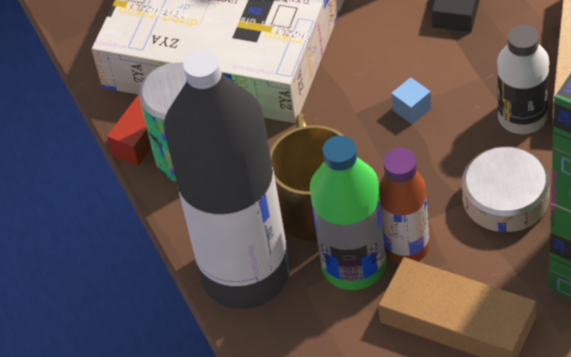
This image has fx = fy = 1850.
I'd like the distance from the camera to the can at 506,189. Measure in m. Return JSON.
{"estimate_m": 1.79}
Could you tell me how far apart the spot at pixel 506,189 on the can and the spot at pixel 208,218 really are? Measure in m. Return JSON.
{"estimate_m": 0.31}
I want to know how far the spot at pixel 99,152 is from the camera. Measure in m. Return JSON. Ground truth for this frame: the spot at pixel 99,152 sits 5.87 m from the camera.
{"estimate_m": 5.87}
